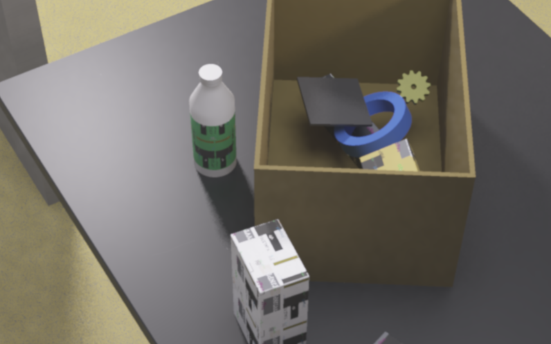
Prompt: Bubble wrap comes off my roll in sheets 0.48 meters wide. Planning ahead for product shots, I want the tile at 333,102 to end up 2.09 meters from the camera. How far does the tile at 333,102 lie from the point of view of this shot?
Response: roughly 1.62 meters

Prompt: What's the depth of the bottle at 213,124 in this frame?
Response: roughly 1.57 meters

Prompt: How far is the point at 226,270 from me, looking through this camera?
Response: roughly 1.54 meters

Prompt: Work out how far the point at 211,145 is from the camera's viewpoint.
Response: roughly 1.6 meters

